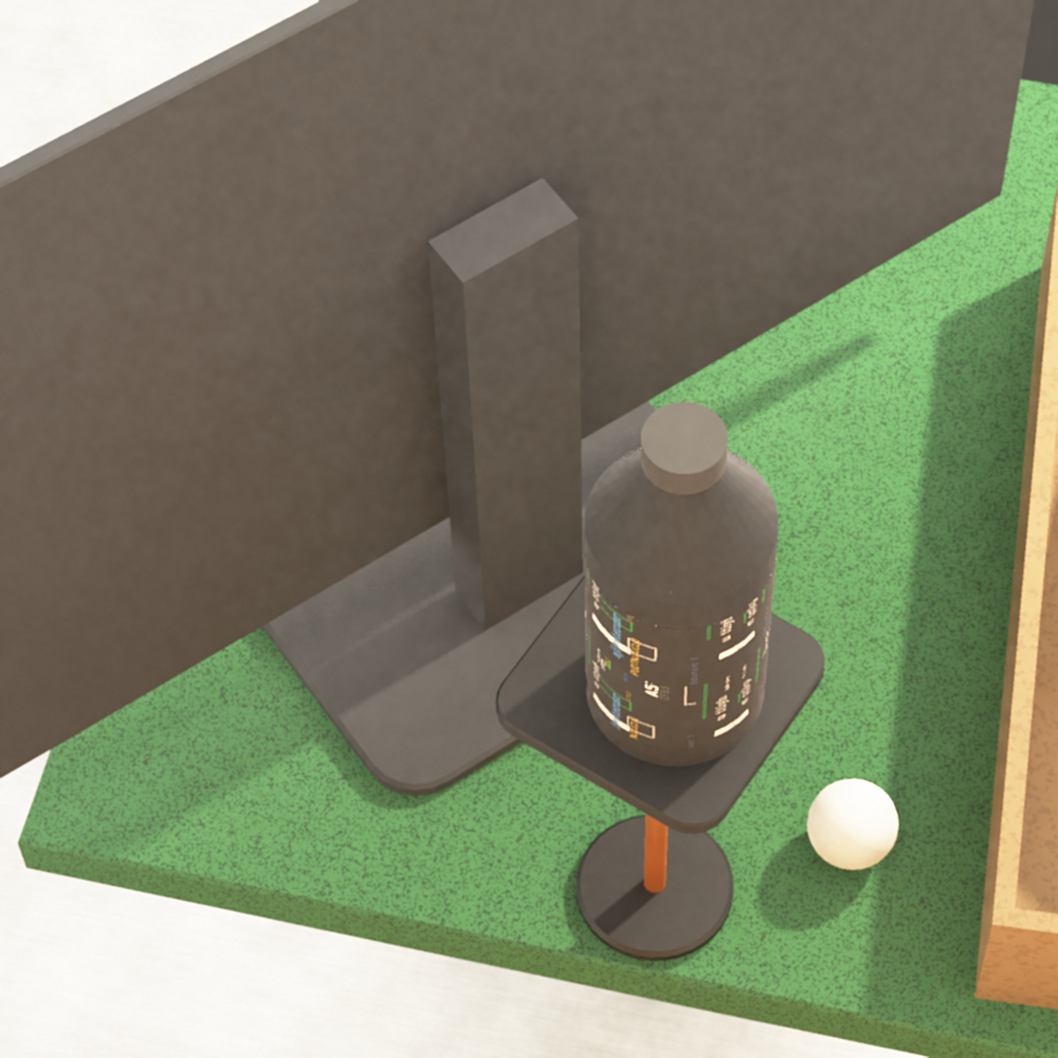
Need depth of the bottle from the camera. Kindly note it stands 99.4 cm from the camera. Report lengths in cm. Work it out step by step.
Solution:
Distance from the camera = 99.4 cm, as given
There's nothing to calculate: the depth is 99.4 cm.
